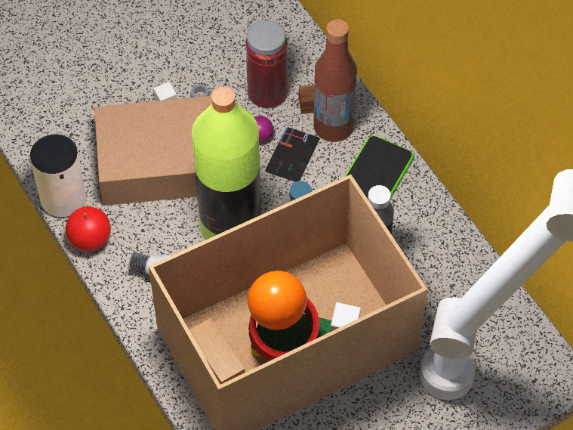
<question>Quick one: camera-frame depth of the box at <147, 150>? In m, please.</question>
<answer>2.36</answer>
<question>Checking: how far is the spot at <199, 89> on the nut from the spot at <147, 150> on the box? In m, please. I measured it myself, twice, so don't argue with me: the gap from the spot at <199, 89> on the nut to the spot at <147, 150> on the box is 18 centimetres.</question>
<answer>0.18</answer>
